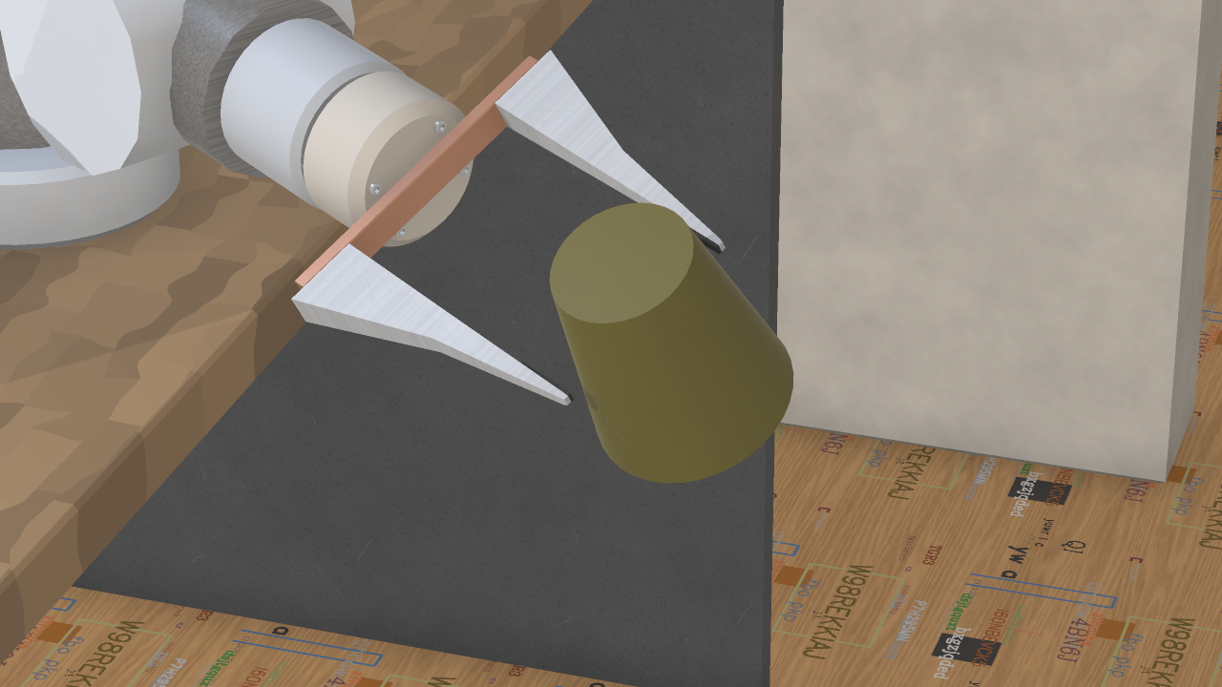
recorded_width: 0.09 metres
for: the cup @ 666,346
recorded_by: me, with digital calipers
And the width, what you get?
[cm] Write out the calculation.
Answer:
Real size = 9.0 cm (your figure)
Answer: 9.0 cm
